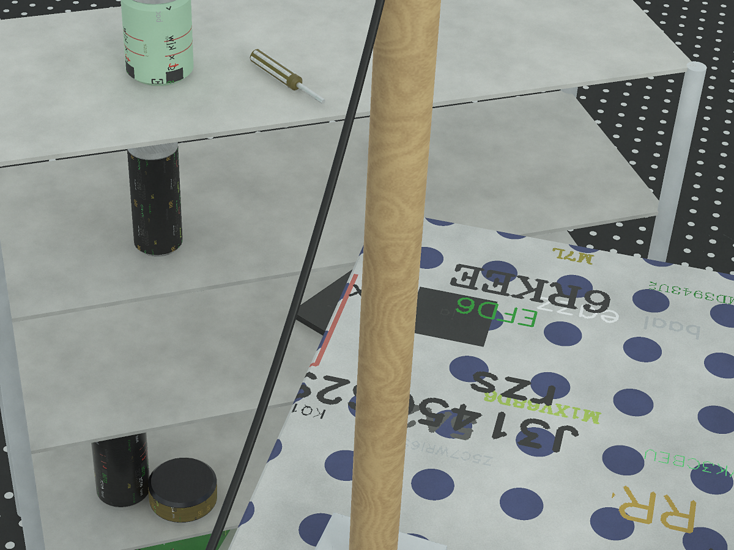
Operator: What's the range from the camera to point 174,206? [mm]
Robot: Close to 1556 millimetres.
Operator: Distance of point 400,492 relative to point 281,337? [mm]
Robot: Close to 254 millimetres.
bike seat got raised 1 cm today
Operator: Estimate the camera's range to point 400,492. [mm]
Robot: Looks like 782 millimetres.
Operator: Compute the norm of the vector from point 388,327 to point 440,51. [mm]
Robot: Around 925 millimetres, point to point.
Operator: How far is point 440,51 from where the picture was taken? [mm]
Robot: Point 440,51 sits about 1580 millimetres away.
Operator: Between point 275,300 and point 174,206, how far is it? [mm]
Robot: Straight line: 315 millimetres.
